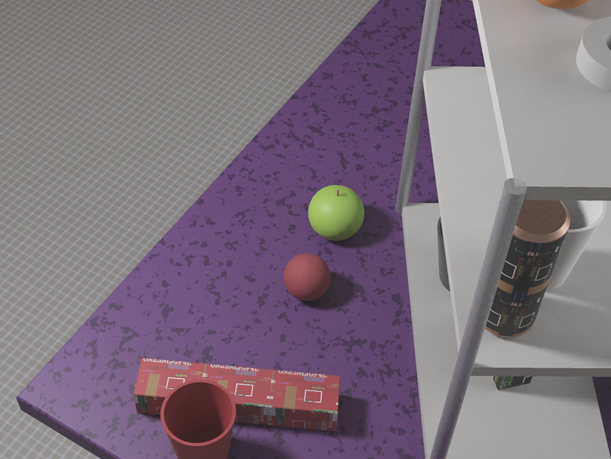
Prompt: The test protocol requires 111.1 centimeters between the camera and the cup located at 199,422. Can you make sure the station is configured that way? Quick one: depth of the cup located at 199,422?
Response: Approximately 100 centimeters.

